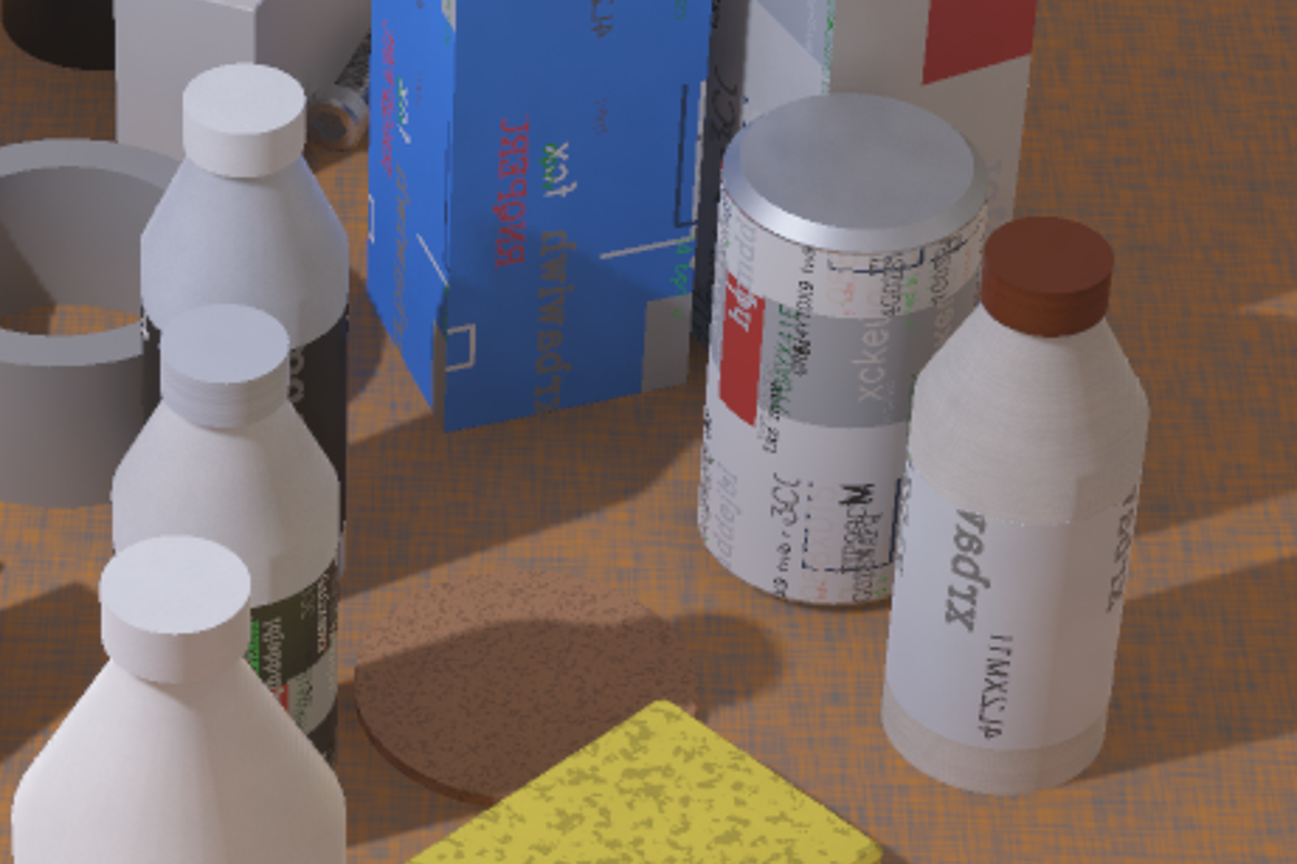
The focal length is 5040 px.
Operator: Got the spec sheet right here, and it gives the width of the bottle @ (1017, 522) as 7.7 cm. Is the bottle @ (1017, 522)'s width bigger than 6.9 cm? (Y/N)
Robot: Y
